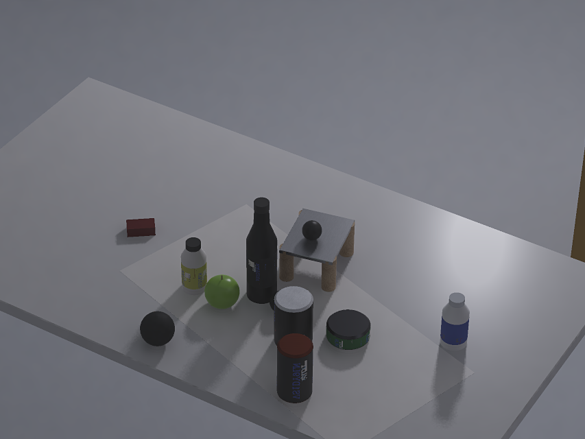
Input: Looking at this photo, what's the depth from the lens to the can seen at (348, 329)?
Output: Roughly 3.65 m from the viewpoint.
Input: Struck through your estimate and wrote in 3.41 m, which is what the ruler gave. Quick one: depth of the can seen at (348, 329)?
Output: 3.41 m, as you mentioned.
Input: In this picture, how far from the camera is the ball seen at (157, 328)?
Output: 3.38 m from the camera.
